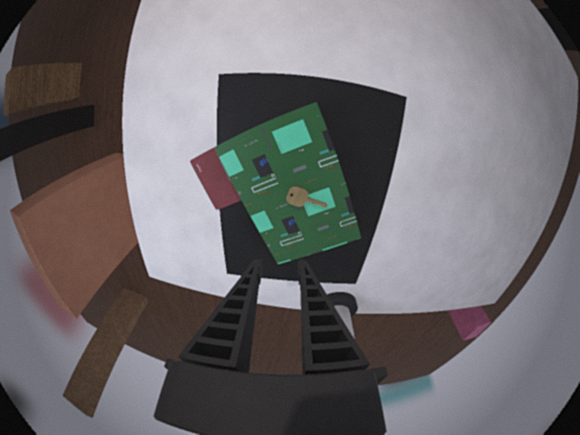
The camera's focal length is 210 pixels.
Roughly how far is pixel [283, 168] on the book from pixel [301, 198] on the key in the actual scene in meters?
0.042 m
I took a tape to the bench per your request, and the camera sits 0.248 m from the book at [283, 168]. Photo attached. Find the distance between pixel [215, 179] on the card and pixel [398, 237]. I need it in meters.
0.325 m
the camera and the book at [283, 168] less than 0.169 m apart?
nope
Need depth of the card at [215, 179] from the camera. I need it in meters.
0.296 m
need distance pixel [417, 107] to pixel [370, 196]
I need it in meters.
0.157 m
